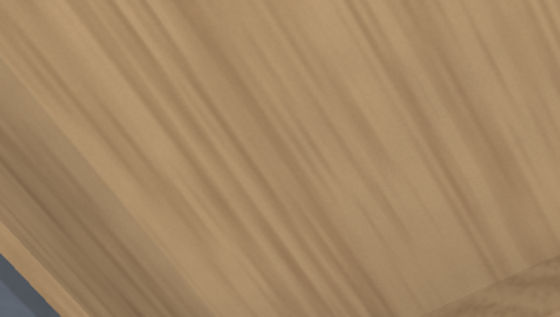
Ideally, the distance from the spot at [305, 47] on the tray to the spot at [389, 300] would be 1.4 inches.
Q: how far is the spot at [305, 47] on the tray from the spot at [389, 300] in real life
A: roughly 3.2 inches
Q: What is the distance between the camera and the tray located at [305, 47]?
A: roughly 8.5 inches
